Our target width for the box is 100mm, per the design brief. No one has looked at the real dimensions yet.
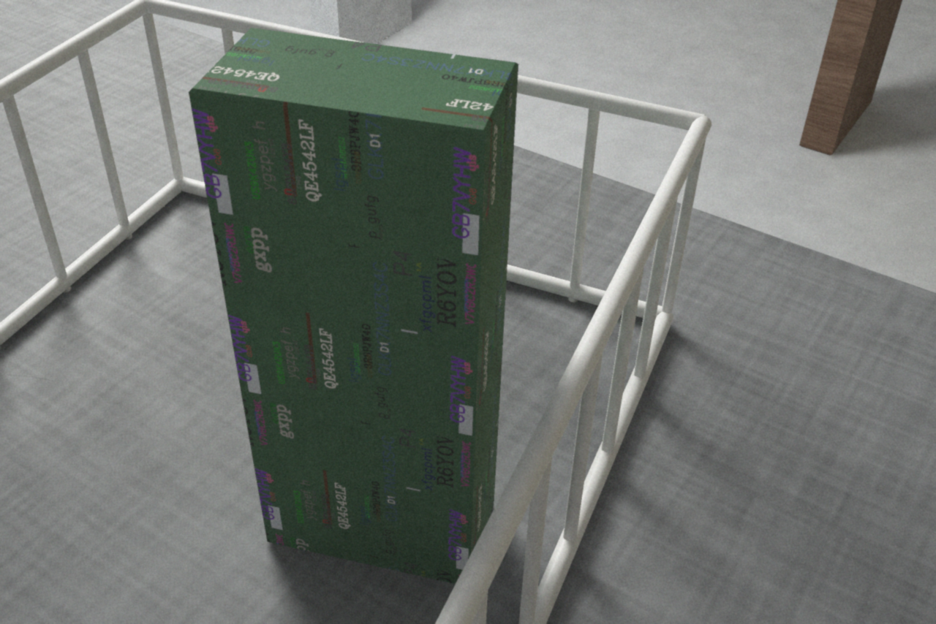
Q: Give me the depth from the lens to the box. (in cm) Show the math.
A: True size ~ 8.6 cm
Edge pixels: (225, 298), (503, 314)
Apparent size = sqrt((503 - 225)**2 + (314 - 298)**2) = 278 px
Focal length ~ 1010 px
Depth = focal length * true size / apparent size = 1010 * 8.6 / 278 = 31.2 cm
